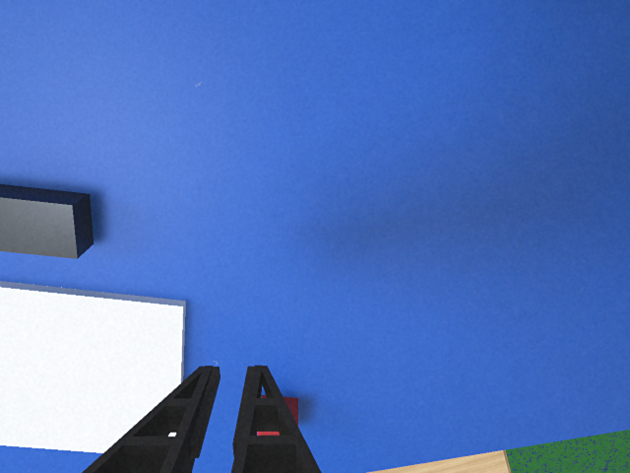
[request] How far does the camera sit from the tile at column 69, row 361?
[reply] ~8.7 inches
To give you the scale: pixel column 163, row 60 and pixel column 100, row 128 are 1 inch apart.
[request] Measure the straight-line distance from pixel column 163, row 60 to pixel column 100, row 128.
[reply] 1 inch
